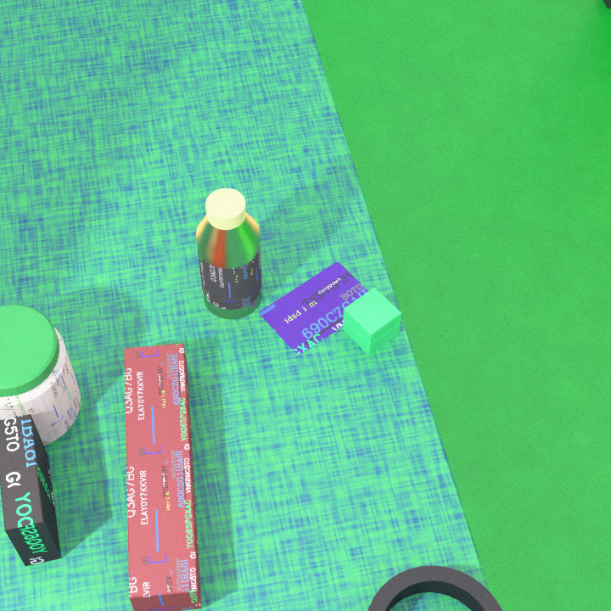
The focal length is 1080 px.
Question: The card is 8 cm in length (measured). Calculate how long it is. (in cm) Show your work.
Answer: Physical span ≈ 8.0 cm (as stated)
So the length is 8.0 cm.
